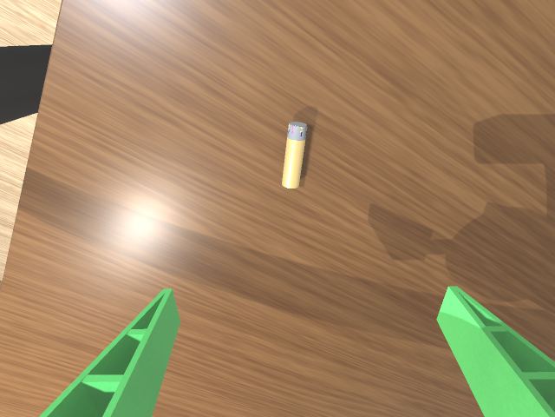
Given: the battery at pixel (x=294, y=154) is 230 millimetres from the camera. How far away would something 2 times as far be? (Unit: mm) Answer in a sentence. Going by the figure you gave, it's 460 millimetres.
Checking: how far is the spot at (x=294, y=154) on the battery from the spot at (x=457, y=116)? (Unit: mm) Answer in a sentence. I get 127 millimetres.
